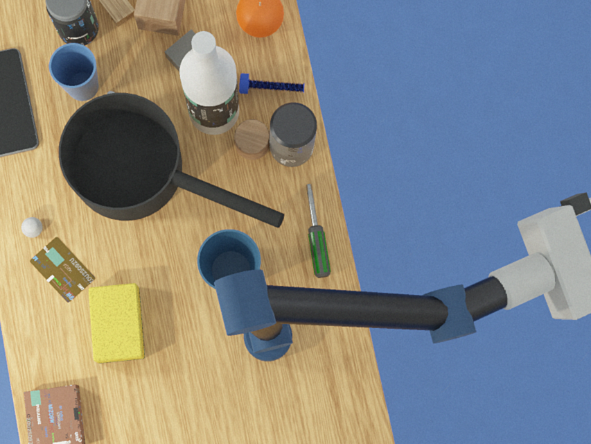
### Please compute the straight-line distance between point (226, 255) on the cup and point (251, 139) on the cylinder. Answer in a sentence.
I'd say 0.17 meters.

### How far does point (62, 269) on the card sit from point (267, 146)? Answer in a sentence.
The distance is about 0.35 meters.

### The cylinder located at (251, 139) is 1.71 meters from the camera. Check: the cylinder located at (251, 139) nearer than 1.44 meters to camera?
nope

